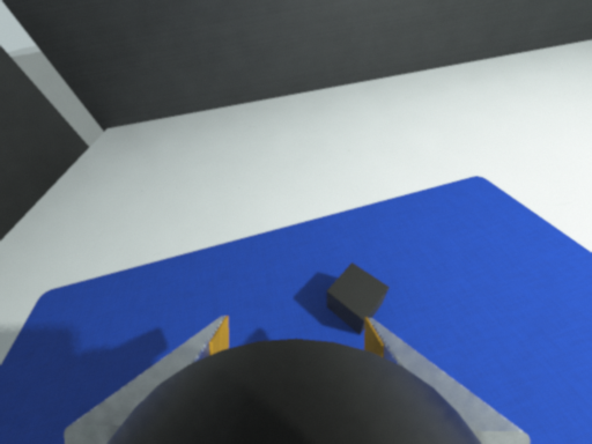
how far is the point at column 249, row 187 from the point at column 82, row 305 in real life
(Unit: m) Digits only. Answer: 0.216
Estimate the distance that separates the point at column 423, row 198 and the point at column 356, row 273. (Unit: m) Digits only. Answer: 0.153
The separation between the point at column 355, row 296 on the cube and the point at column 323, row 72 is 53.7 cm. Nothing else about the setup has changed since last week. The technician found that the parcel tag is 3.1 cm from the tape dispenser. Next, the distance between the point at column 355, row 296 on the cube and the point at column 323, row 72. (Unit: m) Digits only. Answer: 0.537
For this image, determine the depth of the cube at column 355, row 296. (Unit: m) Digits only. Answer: 0.16
